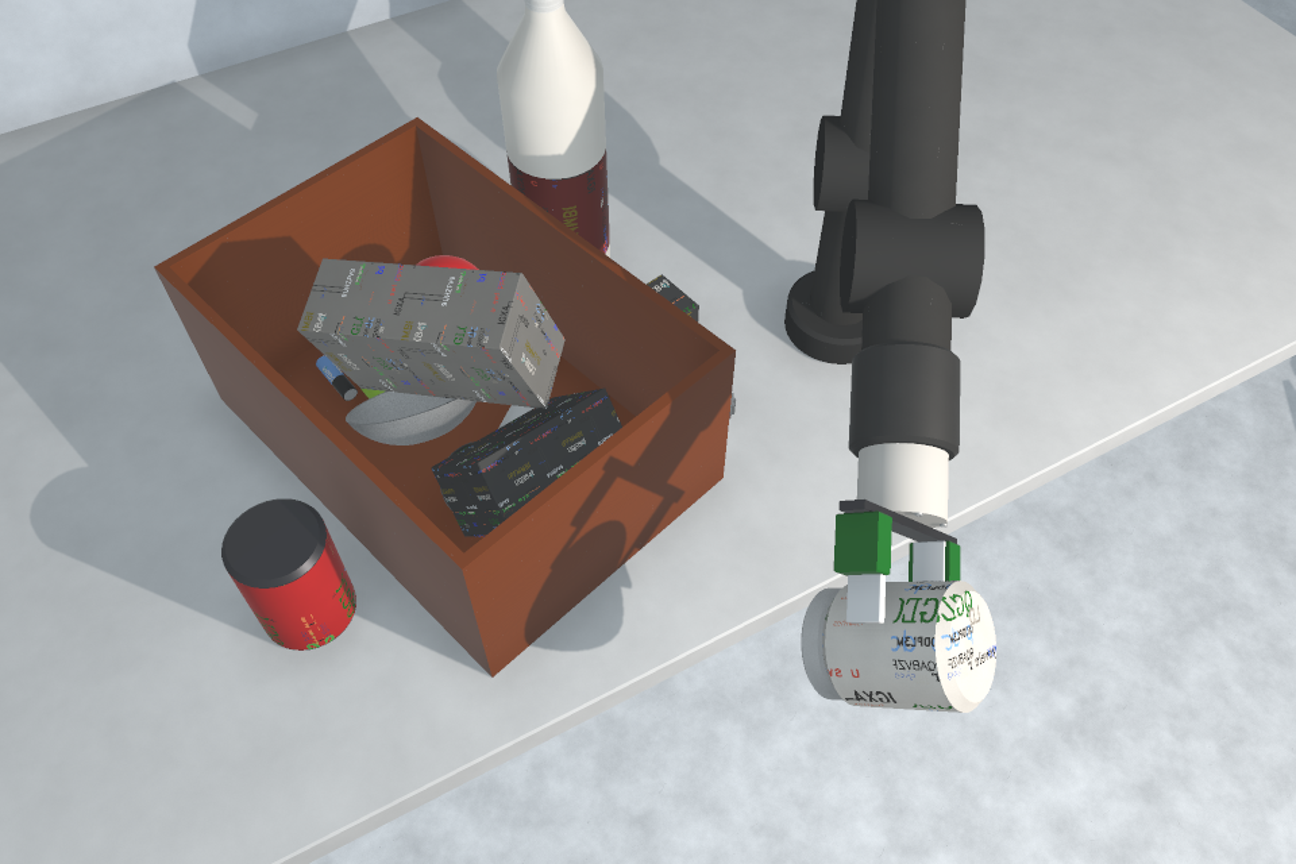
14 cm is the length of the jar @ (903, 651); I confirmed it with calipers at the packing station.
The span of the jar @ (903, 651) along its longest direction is 14 cm.
